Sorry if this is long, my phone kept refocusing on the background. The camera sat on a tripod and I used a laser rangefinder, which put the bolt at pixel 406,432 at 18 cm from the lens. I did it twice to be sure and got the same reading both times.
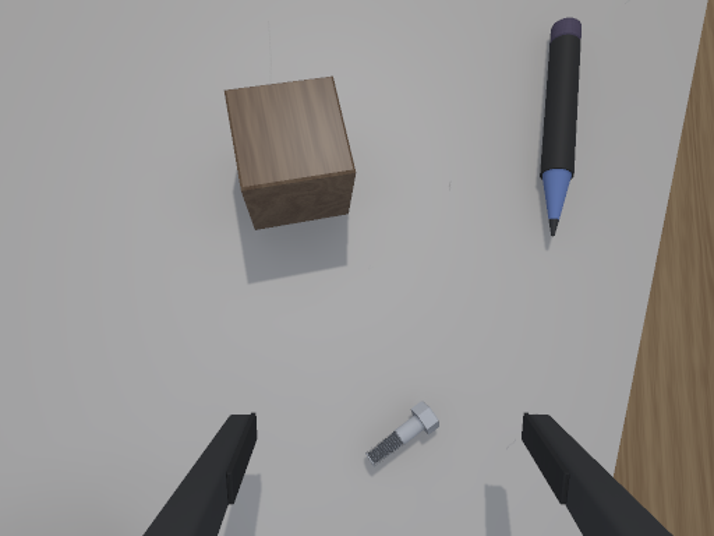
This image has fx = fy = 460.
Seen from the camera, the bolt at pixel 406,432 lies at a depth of 18 cm.
